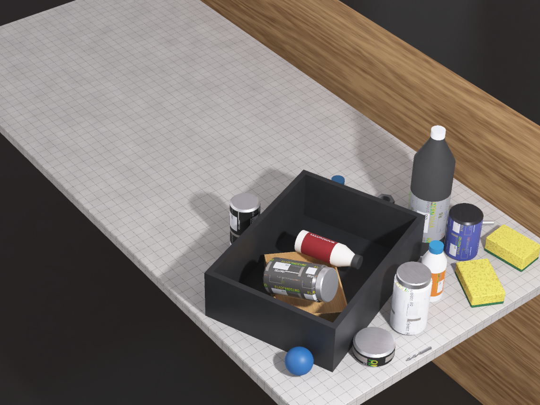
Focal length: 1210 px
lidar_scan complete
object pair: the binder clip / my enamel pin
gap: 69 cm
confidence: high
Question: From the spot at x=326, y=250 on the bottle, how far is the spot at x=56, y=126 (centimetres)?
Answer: approx 85 cm

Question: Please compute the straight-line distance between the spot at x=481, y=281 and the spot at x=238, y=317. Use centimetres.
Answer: approx 53 cm

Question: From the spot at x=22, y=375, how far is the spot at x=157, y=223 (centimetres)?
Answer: approx 91 cm

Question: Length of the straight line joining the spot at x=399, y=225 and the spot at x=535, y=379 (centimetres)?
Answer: That's roughly 75 cm.

